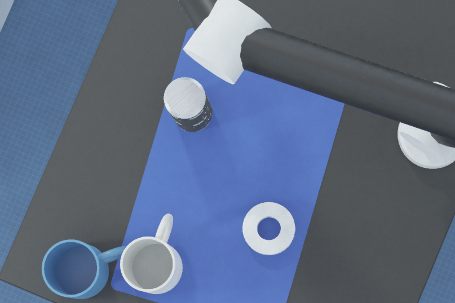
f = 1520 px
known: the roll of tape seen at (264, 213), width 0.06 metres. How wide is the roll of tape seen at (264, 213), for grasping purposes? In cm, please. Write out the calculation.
Actual size ≈ 6.0 cm (as stated)
There's nothing to calculate: the width is 6.0 cm.
